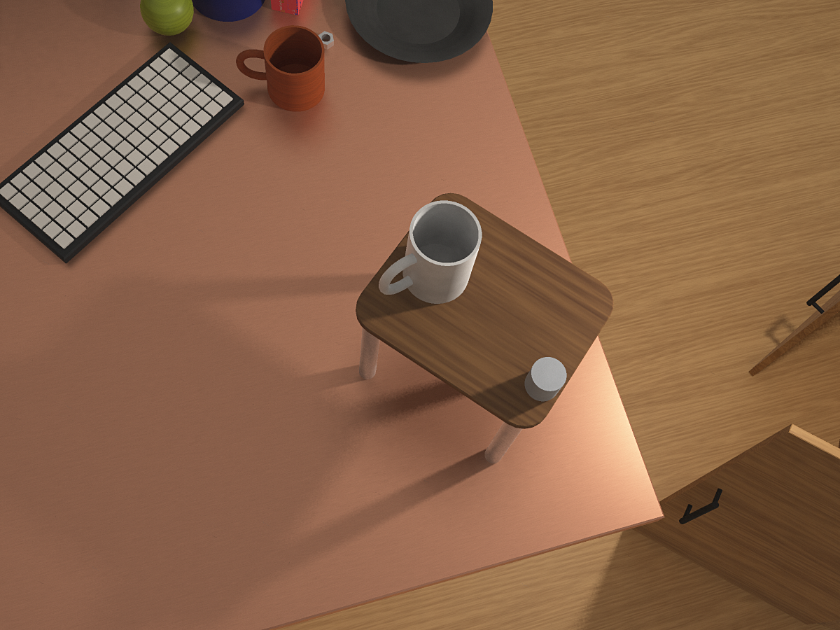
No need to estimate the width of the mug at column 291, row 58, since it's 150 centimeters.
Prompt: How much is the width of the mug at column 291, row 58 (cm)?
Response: That 150 centimeters doesn't fit this picture. I'd estimate 9.4 centimeters.

